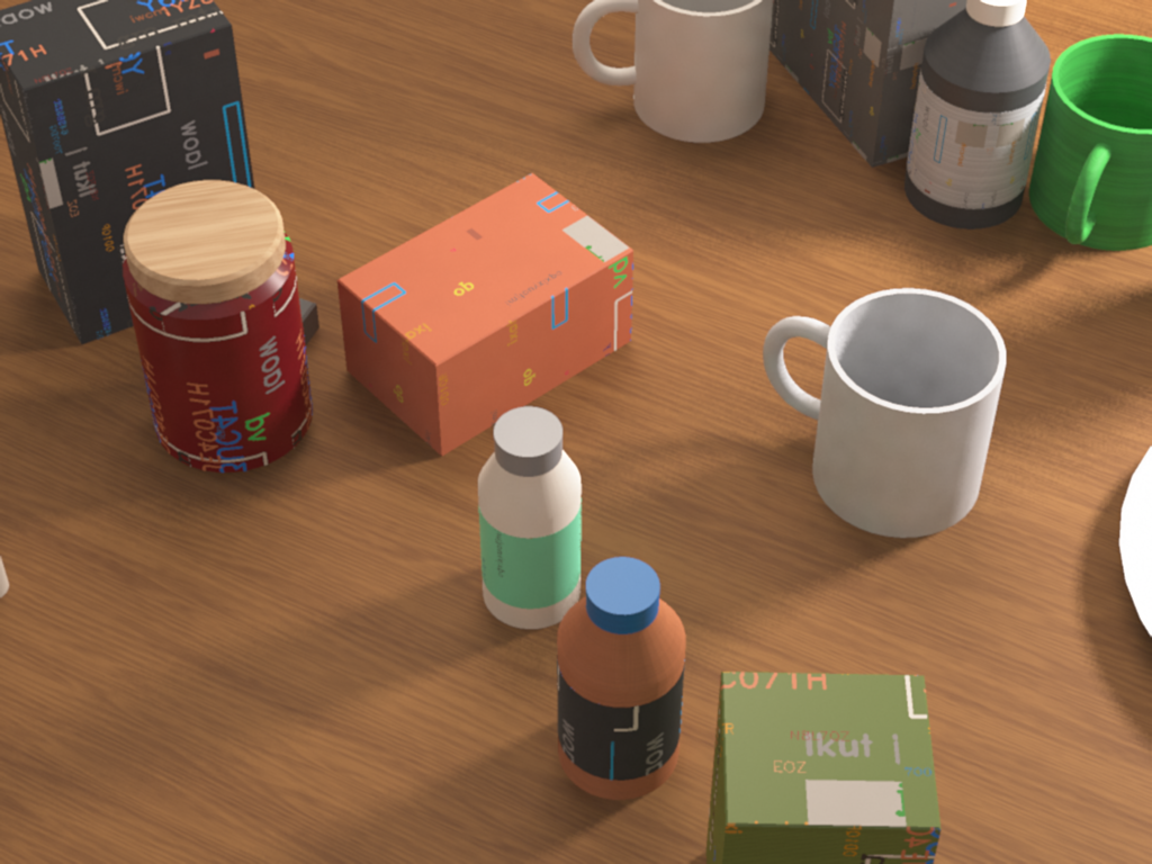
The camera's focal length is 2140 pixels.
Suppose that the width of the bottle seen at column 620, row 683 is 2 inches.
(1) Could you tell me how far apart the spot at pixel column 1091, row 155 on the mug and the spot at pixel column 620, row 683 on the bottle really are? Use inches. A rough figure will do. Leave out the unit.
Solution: 16
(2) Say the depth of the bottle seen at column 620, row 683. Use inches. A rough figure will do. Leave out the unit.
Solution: 33
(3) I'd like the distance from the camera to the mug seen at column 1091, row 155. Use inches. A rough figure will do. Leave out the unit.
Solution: 43
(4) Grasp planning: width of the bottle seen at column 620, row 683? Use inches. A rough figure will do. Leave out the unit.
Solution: 2
